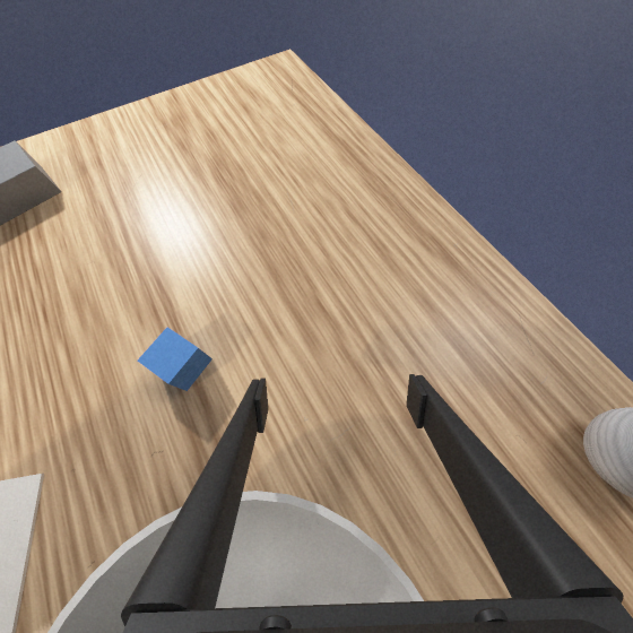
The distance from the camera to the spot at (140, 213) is 23.1 cm.
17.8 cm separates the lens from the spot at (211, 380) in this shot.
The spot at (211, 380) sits 17.8 cm from the camera.
